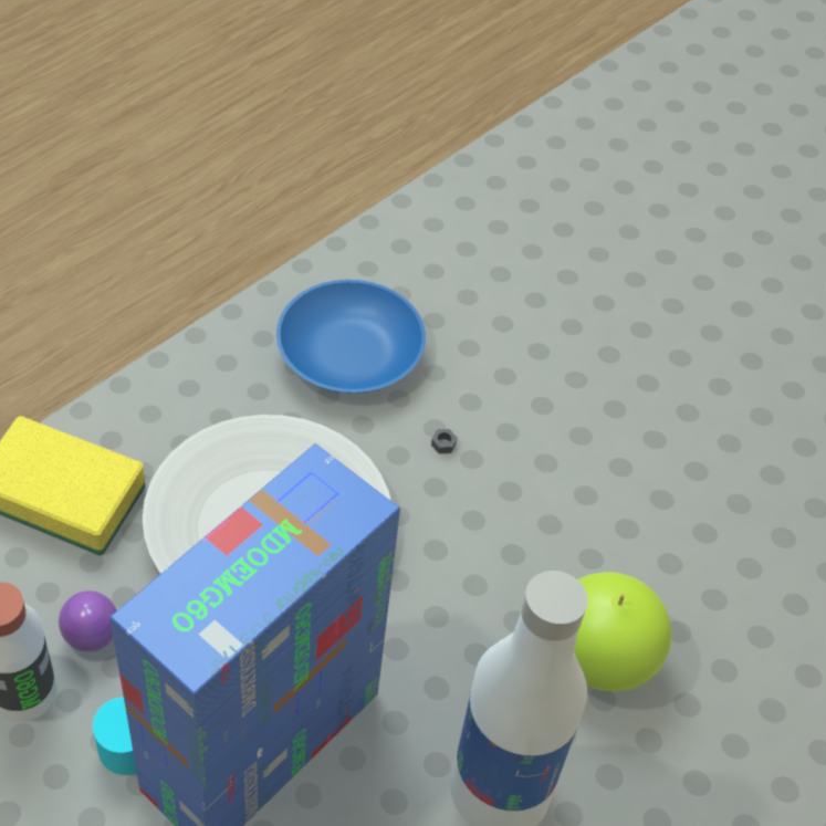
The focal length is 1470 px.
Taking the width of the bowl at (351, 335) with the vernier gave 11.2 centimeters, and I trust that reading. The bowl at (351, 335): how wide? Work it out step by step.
True size = 11.2 cm (from the question)
There's nothing to calculate: the width is 11.2 cm.
